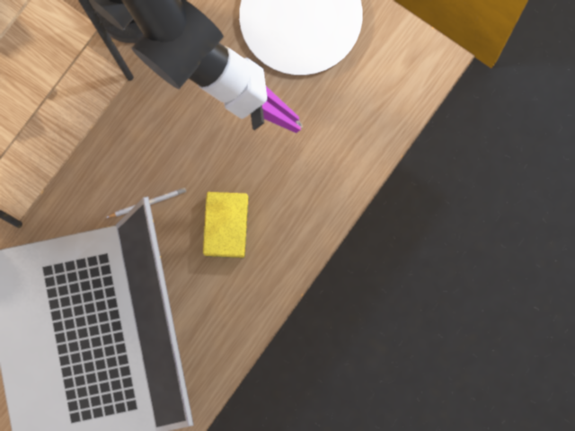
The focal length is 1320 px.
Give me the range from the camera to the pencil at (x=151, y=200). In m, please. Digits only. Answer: 2.21
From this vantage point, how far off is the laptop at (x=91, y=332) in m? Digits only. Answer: 2.17
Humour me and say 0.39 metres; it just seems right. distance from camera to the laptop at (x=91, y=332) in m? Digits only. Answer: 2.17
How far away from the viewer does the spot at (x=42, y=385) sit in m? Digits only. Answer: 2.17
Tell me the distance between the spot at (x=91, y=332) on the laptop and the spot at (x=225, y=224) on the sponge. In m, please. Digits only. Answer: 0.29
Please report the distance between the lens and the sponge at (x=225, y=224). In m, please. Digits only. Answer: 2.18
